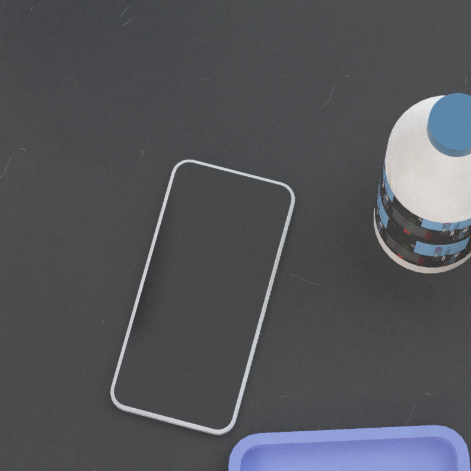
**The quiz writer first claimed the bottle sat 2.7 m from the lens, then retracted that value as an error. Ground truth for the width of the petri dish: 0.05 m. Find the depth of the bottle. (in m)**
1.27 m.

